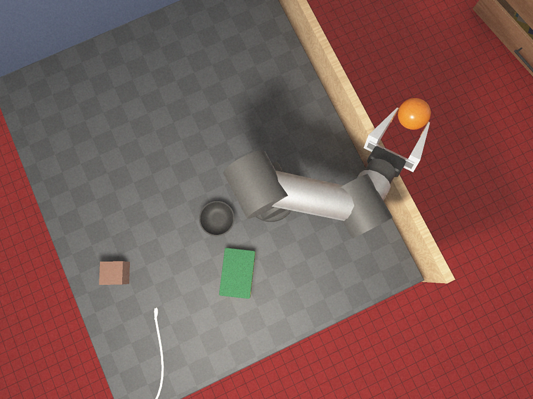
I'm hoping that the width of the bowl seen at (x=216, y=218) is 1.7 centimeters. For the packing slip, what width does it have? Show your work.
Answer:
Distance from the camera ≈ 108.1 cm
Opposite edges: (199, 218), (234, 218)
Size in the image = 234 − 199 = 35 px
Focal length ≈ 440 px
Real size = distance from the camera × size in the image ÷ focal length = 108.1 × 35 ÷ 440 = 8.6 cm
